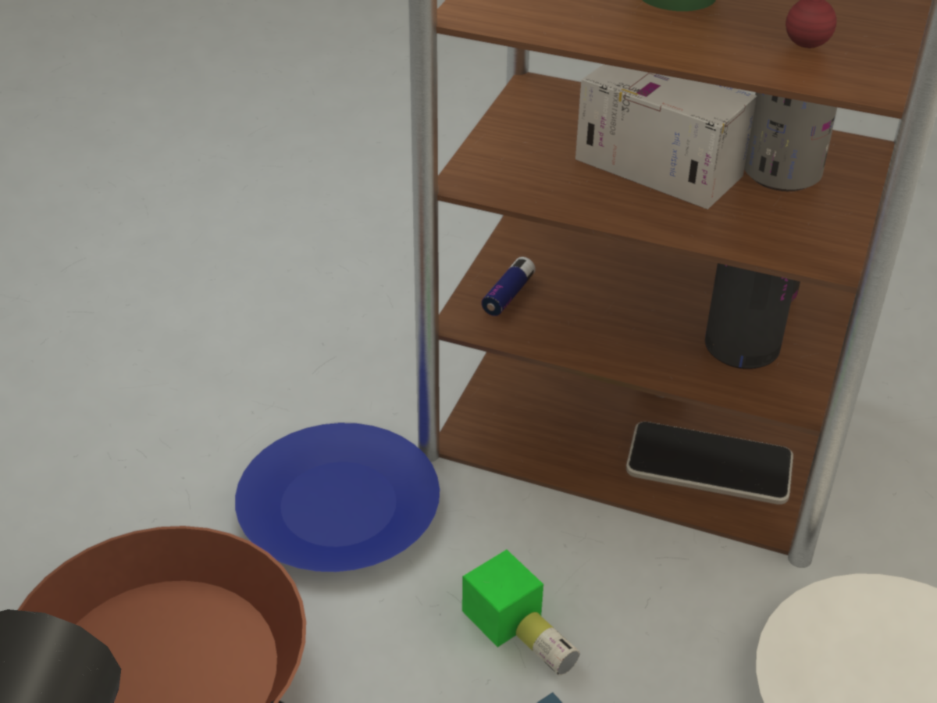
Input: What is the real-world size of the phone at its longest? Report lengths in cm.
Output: 15.1 centimeters.
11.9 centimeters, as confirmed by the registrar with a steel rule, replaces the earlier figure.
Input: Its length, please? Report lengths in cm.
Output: It's 11.9 centimeters long.
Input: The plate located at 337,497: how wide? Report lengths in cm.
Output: 14.7 centimeters
